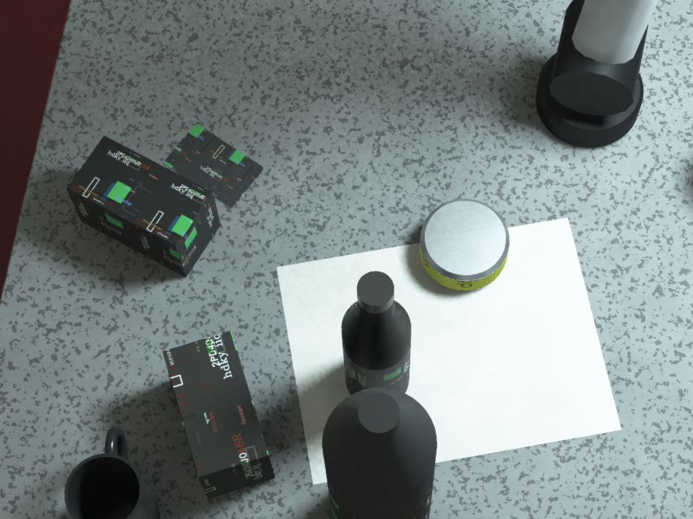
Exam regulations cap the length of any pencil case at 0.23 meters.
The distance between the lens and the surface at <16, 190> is 2.41 meters.
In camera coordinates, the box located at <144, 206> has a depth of 1.41 meters.
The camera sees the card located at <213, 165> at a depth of 1.51 meters.
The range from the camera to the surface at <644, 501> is 1.37 meters.
